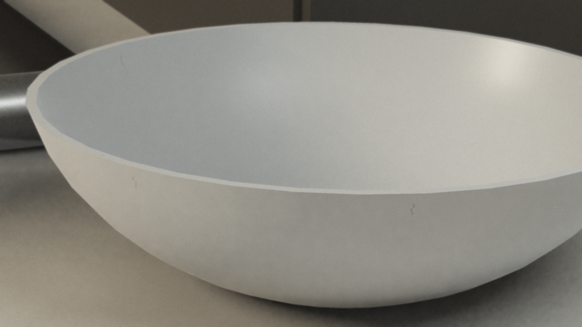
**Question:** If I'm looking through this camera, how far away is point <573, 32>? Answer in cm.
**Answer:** About 61.9cm

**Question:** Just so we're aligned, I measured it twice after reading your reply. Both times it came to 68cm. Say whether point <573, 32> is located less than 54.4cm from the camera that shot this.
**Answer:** No

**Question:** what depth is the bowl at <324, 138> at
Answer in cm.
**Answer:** About 58.1cm

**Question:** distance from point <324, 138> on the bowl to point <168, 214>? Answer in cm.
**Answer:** About 15.7cm

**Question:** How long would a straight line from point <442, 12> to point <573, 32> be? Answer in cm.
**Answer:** About 6.5cm

